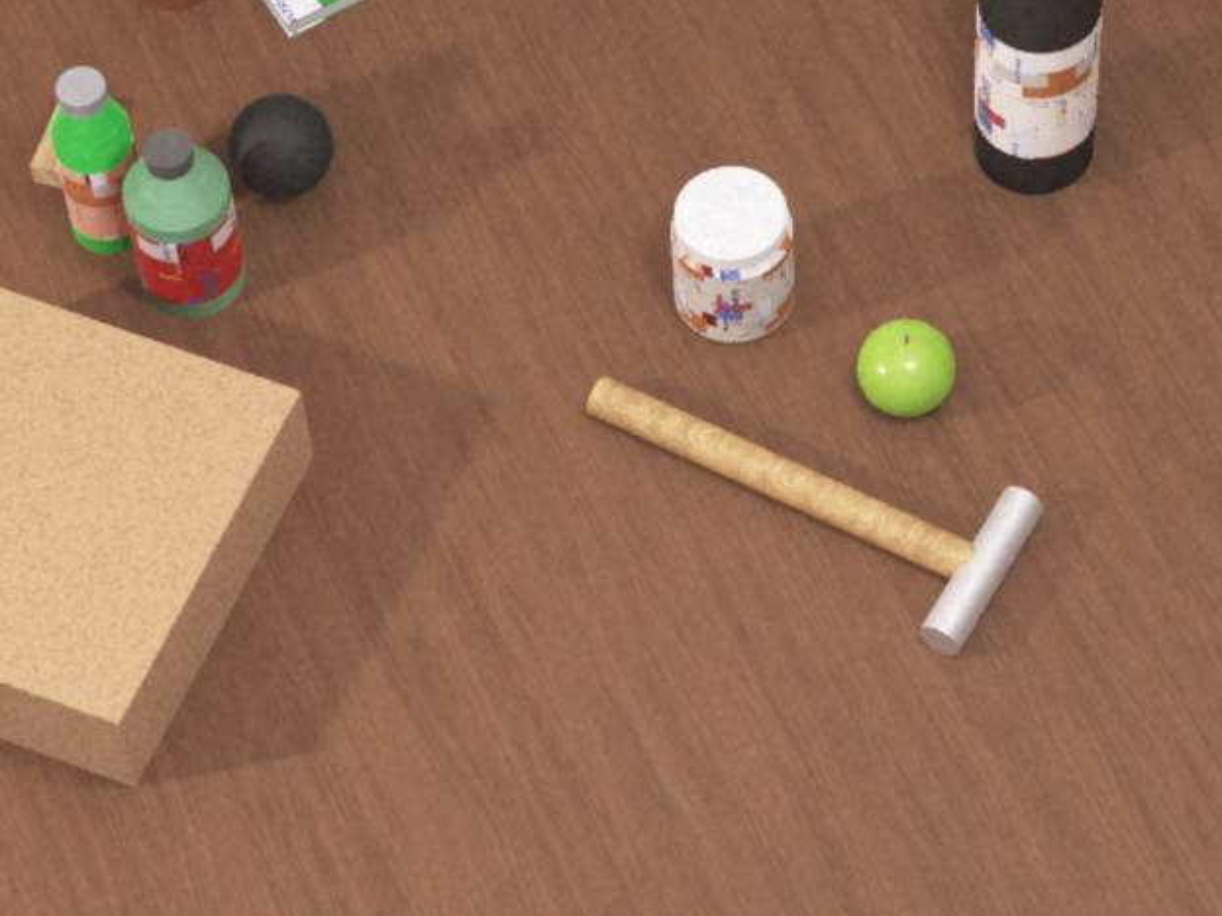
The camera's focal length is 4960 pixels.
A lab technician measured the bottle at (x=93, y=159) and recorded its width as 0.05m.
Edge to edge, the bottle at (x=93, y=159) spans 0.05m.
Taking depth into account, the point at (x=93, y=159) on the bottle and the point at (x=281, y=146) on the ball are 0.13m apart.
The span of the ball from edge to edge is 0.07m.
